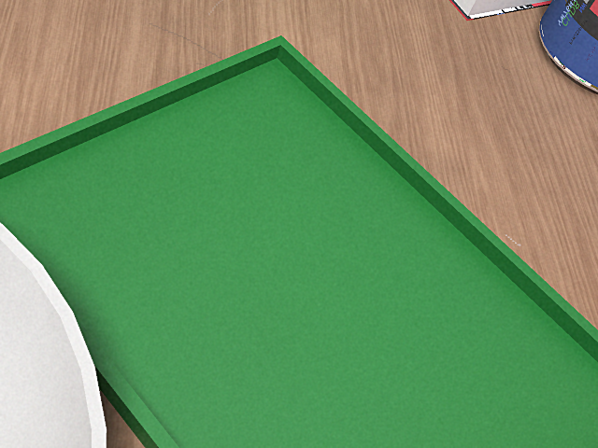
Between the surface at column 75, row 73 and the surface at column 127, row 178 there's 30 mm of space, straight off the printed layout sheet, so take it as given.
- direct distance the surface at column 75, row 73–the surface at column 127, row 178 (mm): 30
